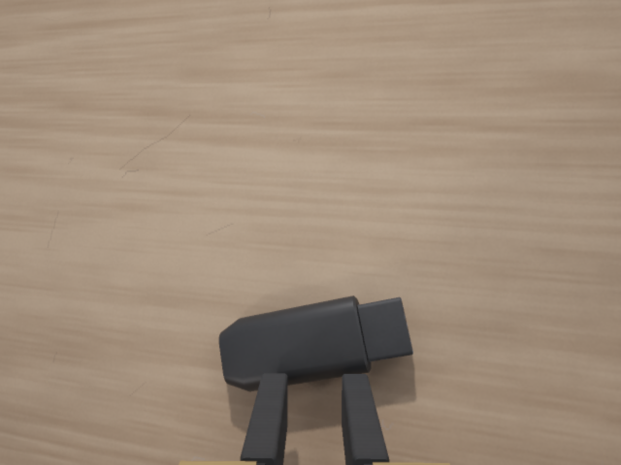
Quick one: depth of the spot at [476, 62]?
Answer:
128 mm.
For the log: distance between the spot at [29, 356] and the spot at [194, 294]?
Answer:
62 mm.
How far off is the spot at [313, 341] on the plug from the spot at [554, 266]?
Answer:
65 mm.
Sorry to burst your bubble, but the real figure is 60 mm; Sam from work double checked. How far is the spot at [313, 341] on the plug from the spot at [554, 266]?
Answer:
60 mm.
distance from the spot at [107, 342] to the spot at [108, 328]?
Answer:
4 mm.
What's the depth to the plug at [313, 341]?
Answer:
107 mm.
